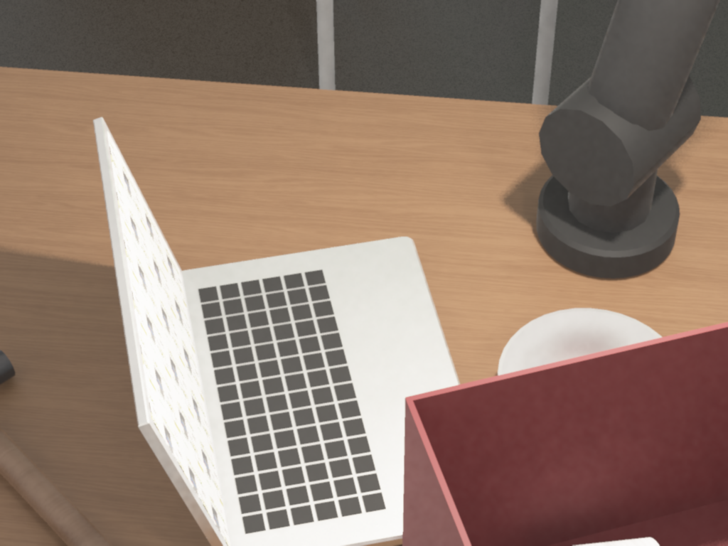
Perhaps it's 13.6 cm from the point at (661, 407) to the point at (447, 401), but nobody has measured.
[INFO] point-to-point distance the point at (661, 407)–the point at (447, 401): 17.6 cm.
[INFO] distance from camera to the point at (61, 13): 315.4 cm.
